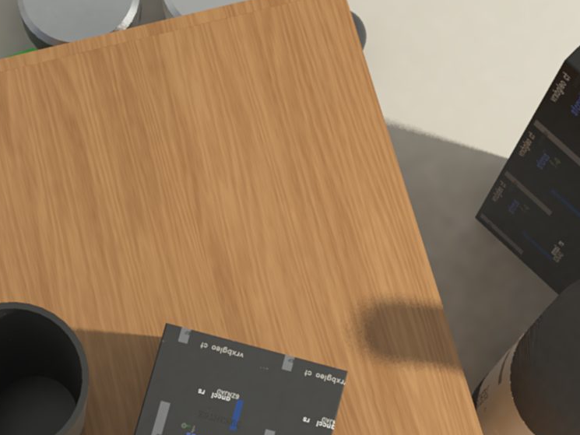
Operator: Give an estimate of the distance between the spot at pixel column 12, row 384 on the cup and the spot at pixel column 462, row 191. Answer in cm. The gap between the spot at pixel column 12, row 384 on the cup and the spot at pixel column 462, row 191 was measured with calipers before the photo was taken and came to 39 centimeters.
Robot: 39 centimetres
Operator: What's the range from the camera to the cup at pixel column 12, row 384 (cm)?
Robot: 75.8 centimetres
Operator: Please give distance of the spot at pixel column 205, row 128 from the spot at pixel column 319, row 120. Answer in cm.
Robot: 6 centimetres
